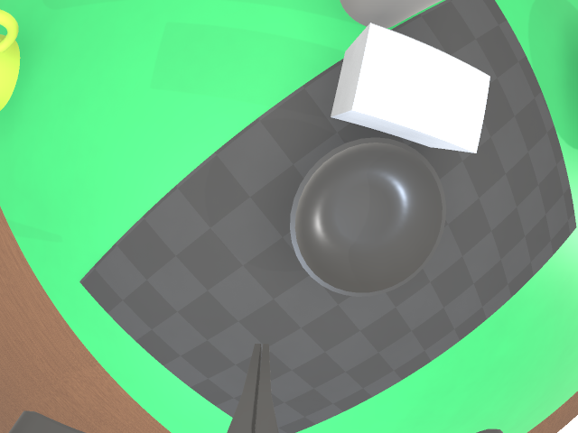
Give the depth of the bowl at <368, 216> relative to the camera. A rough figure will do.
Around 8 inches.

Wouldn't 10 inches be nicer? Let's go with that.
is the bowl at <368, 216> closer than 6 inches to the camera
No.

